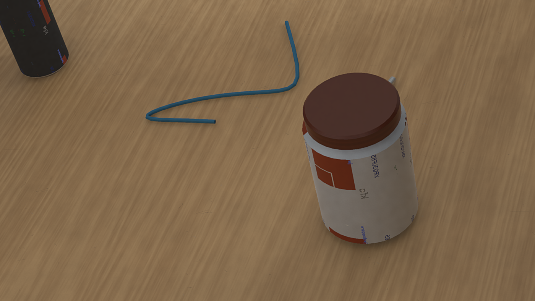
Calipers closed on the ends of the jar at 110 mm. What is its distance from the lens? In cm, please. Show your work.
Real size ≈ 11.0 cm (from the question)
Opposite edges: (343, 74), (381, 241)
Size in the image = √((381 − 343)² + (241 − 74)²) = 171 px
Focal length ≈ 1120 px
Distance = focal length × real size ÷ size in the image = 1120 × 11.0 ÷ 171 = 72.0 cm
